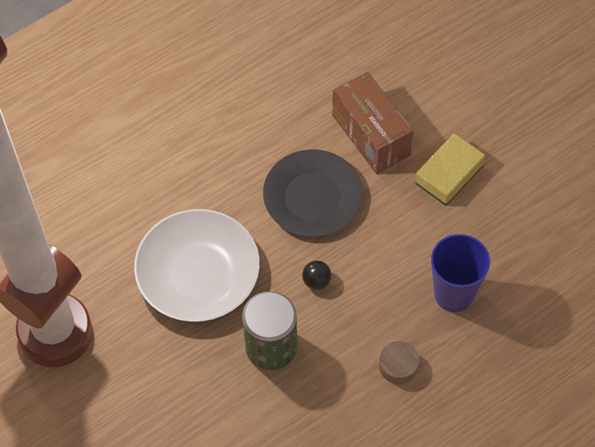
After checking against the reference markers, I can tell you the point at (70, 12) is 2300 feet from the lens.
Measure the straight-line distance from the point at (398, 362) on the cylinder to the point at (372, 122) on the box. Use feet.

1.2 feet

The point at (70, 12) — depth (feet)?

Roughly 8 feet. The 2300 feet figure must have the wrong number or unit.

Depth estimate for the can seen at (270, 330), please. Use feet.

6.8 feet

